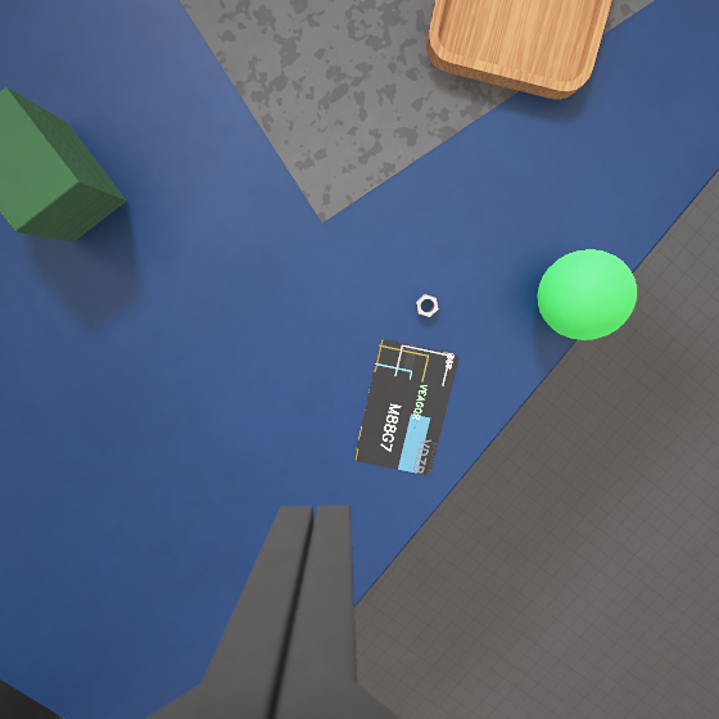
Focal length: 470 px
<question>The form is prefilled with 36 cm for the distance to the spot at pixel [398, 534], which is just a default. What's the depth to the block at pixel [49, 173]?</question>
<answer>24.5 cm.</answer>
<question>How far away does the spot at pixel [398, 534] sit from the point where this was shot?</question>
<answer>33.5 cm.</answer>
